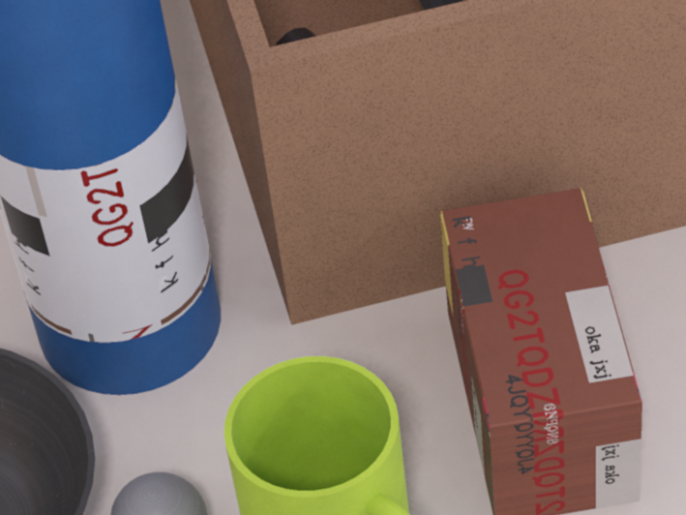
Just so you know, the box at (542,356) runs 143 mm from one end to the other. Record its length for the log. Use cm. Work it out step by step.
Physical size ≈ 14.3 cm (given)
No estimate is needed, so the answer is 14.3 cm.
